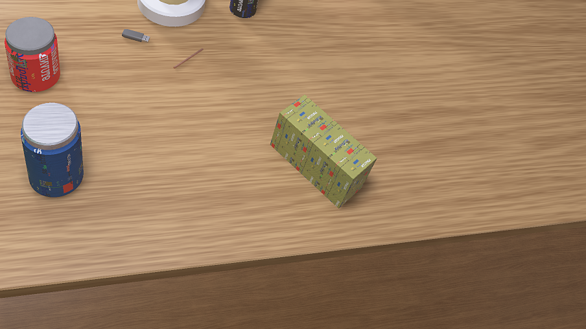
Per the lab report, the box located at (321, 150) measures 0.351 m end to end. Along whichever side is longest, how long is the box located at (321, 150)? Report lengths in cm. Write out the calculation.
True size = 35.1 cm (as stated)
Answer: 35.1 cm
